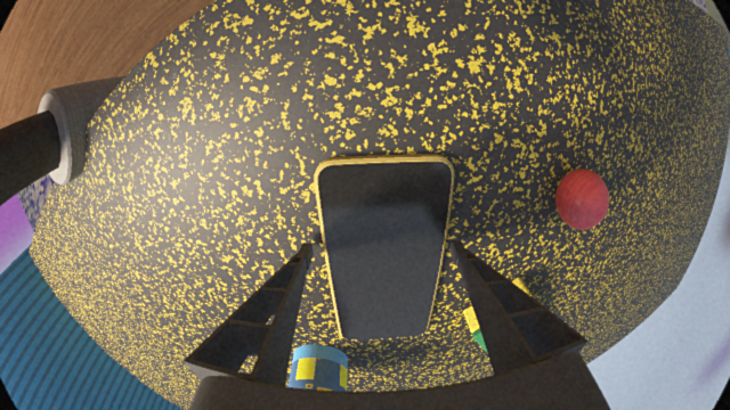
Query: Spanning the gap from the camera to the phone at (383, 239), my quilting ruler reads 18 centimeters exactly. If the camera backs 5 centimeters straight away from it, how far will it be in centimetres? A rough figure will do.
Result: 23 centimeters
